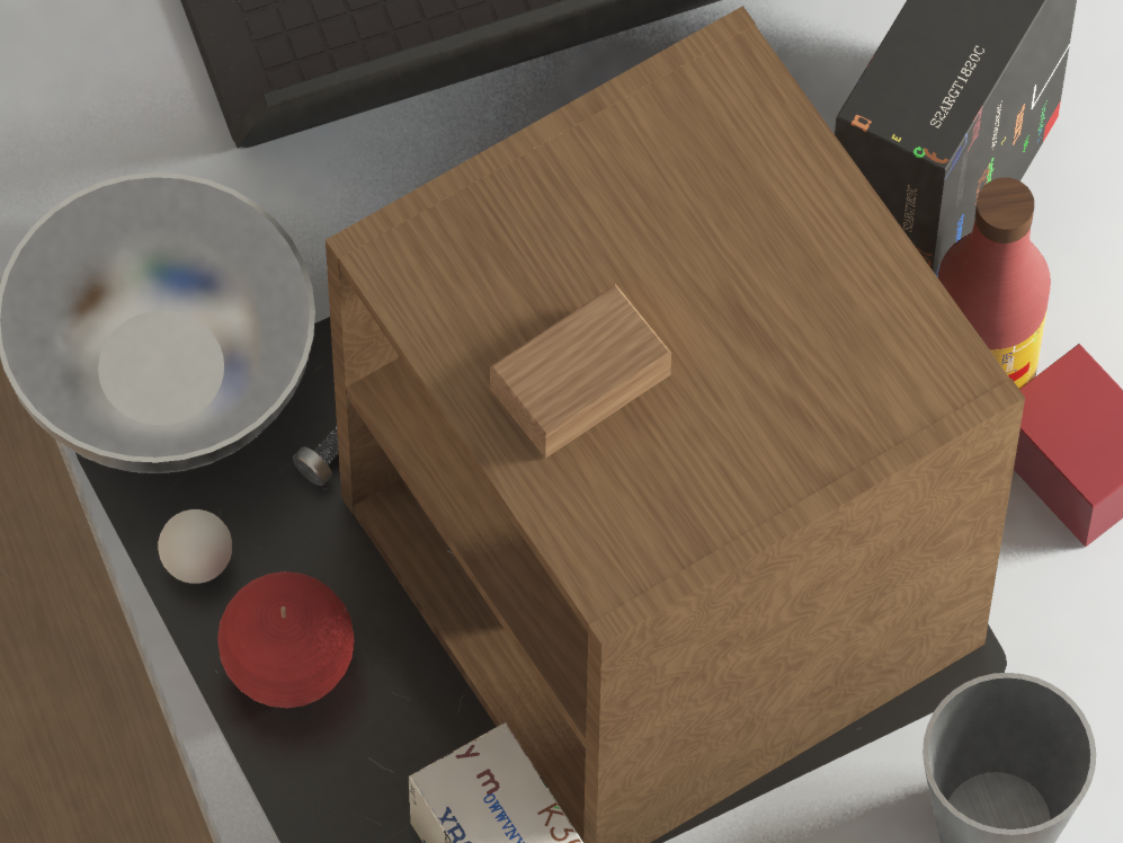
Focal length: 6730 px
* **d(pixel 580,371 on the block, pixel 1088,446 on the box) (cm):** 41
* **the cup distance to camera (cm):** 360
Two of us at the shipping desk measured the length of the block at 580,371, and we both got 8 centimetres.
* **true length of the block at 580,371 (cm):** 8
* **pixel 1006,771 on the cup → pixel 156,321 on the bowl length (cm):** 52
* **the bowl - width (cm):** 17
